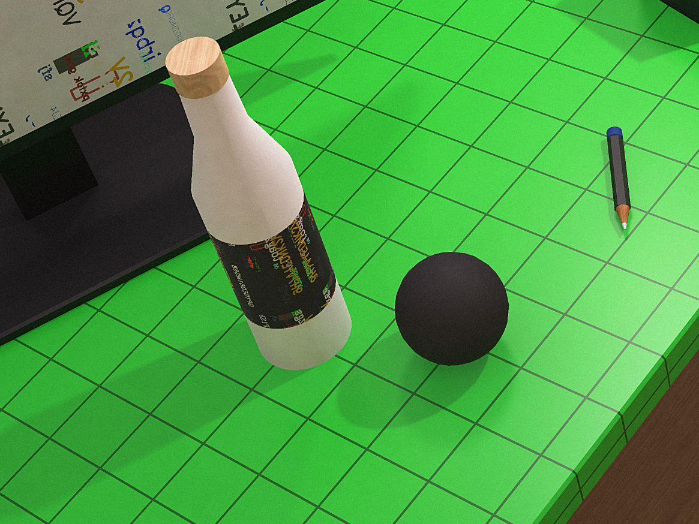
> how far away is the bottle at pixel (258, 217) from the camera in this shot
98.7 centimetres
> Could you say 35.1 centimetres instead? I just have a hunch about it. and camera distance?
98.7 centimetres
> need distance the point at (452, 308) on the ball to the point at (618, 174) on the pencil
17.4 centimetres
